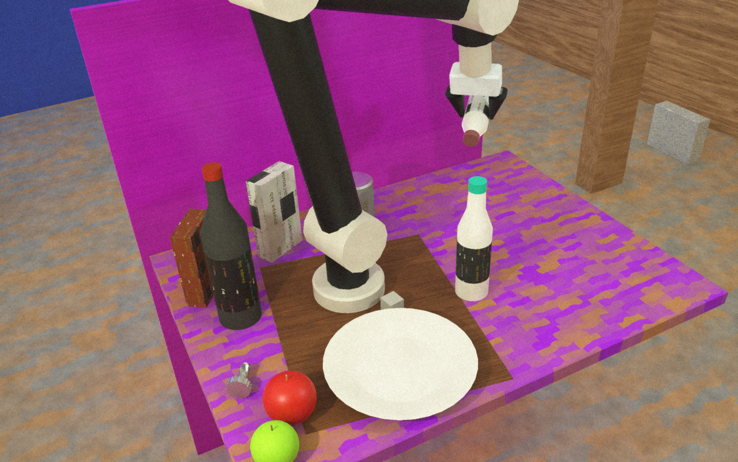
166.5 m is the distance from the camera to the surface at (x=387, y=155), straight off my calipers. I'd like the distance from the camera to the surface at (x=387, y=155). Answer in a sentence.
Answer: I think there's been a mix-up: it looks like 166.5 centimeters, not 166.5 m.
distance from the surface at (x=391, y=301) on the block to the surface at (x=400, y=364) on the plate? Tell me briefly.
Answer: Estimated: 12.9 centimeters.
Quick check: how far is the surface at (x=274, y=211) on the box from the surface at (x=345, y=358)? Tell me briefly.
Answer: Looks like 34.7 centimeters.
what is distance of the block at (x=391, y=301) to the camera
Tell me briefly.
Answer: Depth: 116.4 centimeters.
